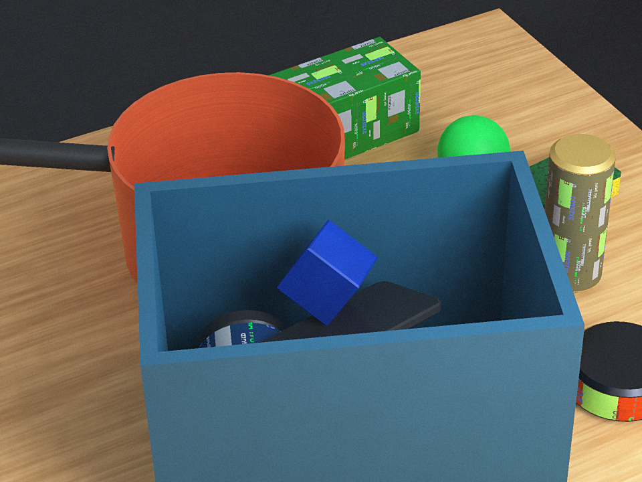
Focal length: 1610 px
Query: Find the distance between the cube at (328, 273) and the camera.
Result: 118.6 cm
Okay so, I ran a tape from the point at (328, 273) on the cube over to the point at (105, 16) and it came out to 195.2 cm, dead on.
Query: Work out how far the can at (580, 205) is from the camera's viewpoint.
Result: 128 cm
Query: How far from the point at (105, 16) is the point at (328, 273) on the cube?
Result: 195.2 cm
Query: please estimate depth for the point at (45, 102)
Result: 280.8 cm
